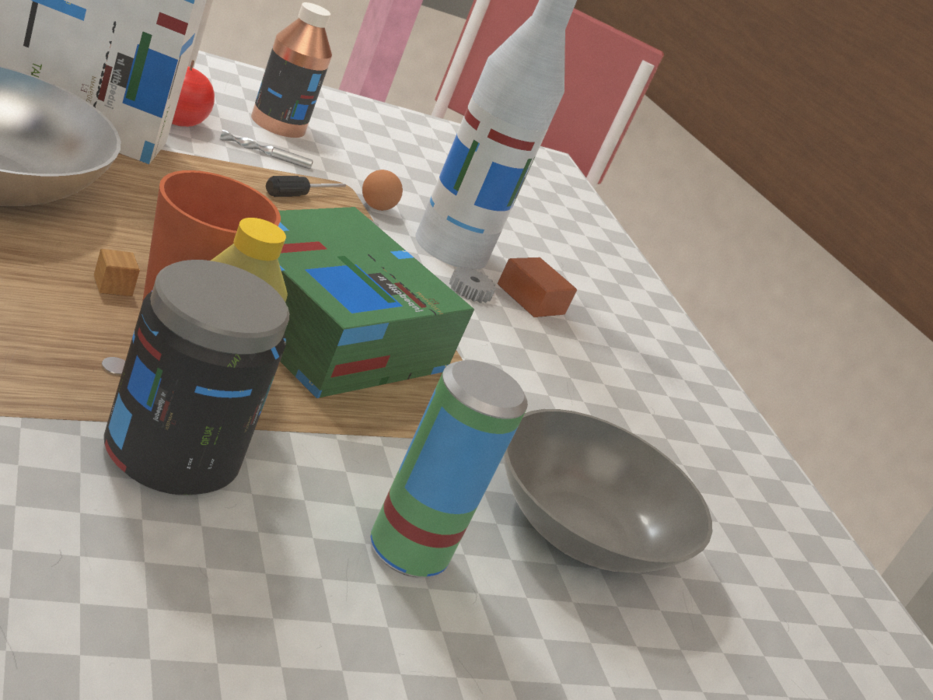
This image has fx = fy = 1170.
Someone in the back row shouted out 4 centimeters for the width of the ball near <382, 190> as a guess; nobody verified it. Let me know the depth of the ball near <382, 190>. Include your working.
Actual span ≈ 3.8 cm
Endpoints: (362, 190), (402, 190)
Span in pixels = 402 − 362 = 40 px
Distance from the camera = focal length × actual span ÷ span in pixels = 1170 × 3.8 ÷ 40 = 111.2 cm
